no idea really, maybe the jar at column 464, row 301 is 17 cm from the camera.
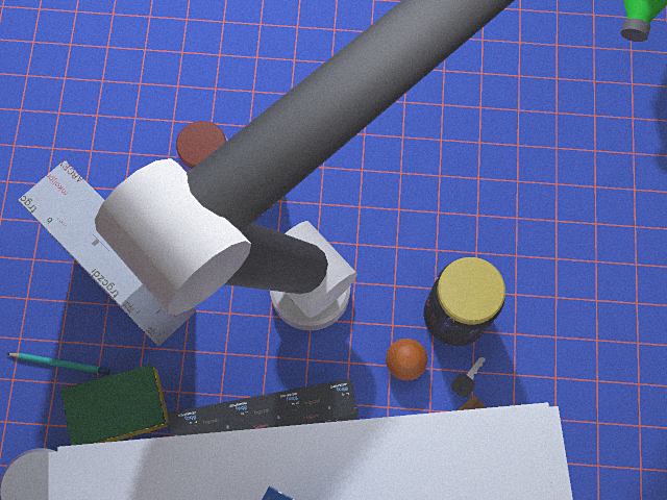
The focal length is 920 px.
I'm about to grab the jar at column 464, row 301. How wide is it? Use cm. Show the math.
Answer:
Distance from the camera ≈ 97.1 cm
Edge pixels: (436, 278), (490, 324)
Size in the image = √((490 - 436)² + (324 - 278)²) = 71 px
Actual size = distance from the camera × size in the image / focal length = 97.1 × 71 / 920 = 7.5 cm
